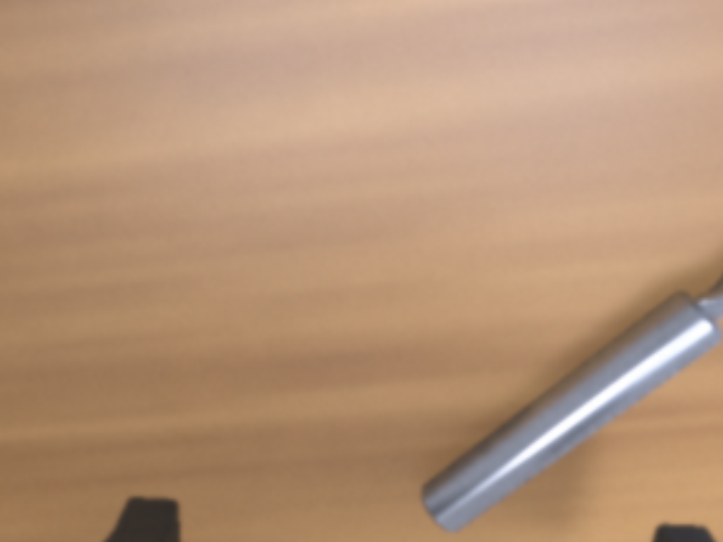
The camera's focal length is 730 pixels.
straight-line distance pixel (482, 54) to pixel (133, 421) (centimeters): 6.1
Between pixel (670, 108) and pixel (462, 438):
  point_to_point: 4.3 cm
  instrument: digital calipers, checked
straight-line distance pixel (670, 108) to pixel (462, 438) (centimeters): 4.3
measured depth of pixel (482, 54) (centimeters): 7.2
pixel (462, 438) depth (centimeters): 8.8
